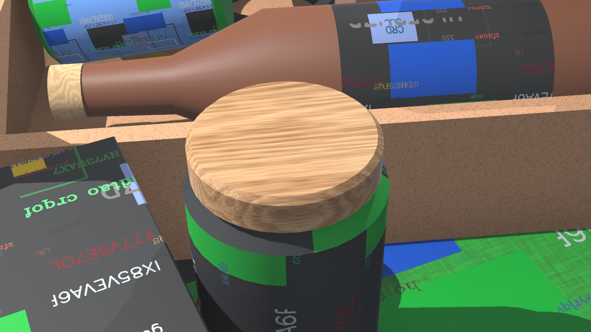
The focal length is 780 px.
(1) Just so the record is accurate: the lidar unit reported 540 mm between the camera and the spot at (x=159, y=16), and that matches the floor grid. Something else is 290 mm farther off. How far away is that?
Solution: 830 mm
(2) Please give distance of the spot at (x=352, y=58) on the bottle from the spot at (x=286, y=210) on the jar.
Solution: 218 mm
